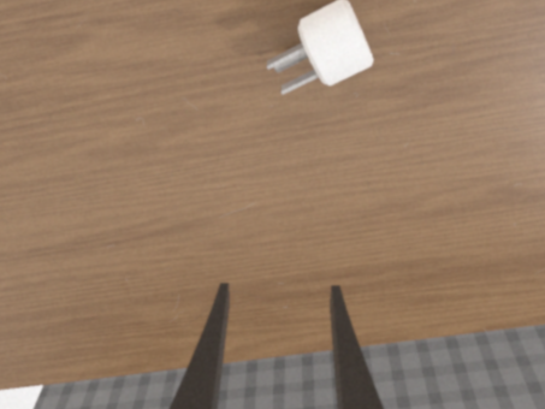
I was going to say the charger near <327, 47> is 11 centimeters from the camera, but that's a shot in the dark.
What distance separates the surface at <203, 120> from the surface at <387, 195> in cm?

10.4 centimeters

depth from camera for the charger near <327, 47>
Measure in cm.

21.4 centimeters

